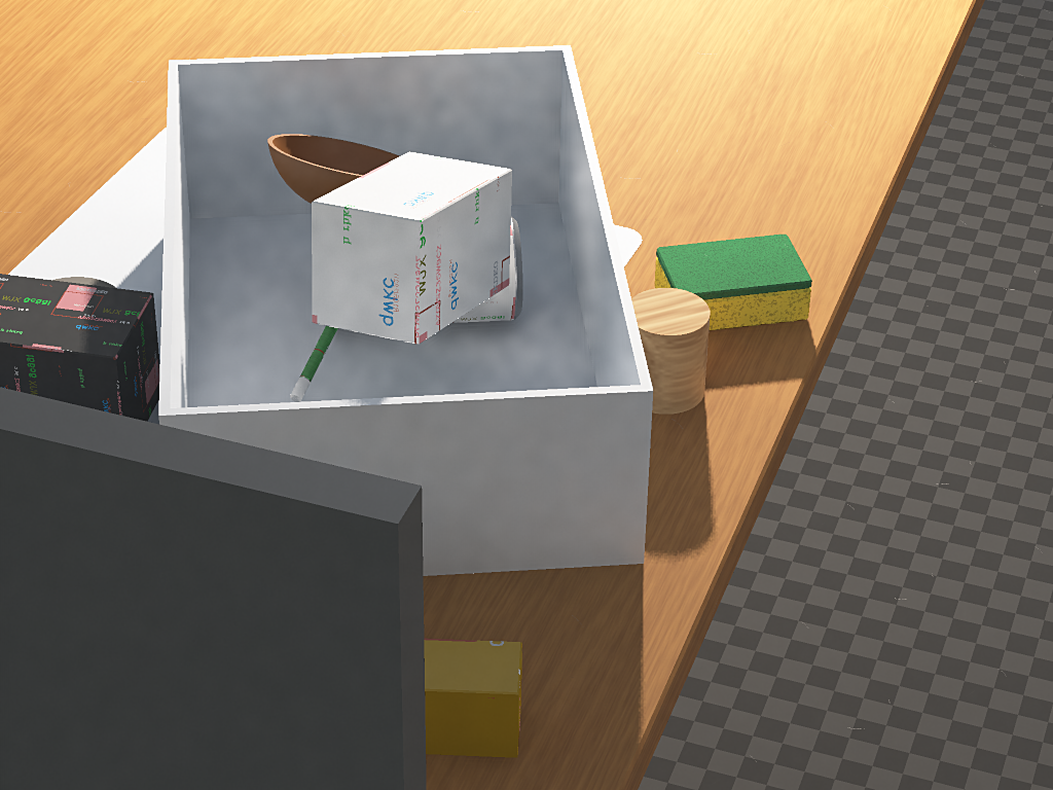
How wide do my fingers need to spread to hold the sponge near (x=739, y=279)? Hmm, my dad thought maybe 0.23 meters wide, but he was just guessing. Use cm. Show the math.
Distance: about 156.0 cm
Edges: (681, 289), (808, 275)
Apparent size = sqrt((808 - 681)^2 + (289 - 275)^2) = 128 px
Focal length: about 2480 px
True size = distance * apparent size / focal length = 156.0 * 128 / 2480 = 8.1 cm
